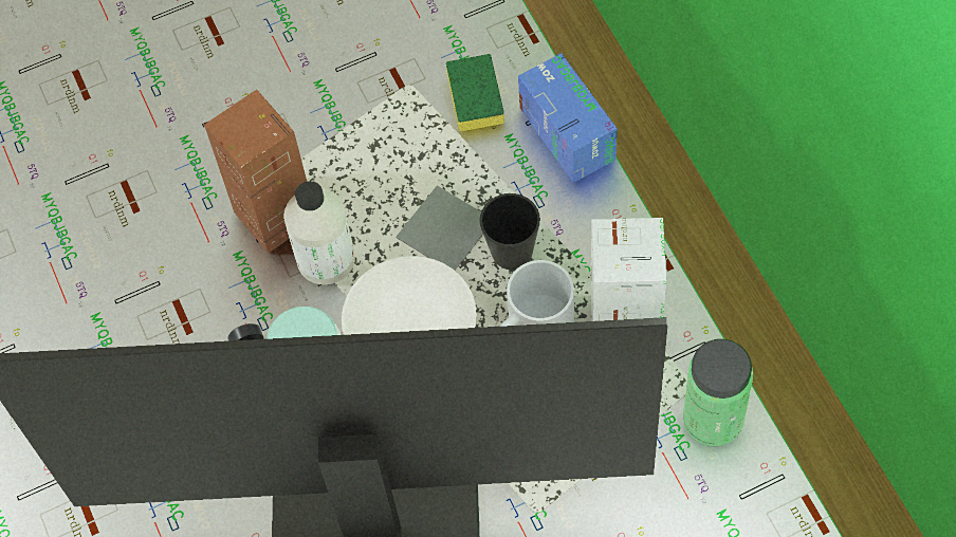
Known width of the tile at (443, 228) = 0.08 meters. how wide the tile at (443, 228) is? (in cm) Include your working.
Physical size = 8.0 cm (as stated)
No estimate is needed, so the answer is 8.0 cm.
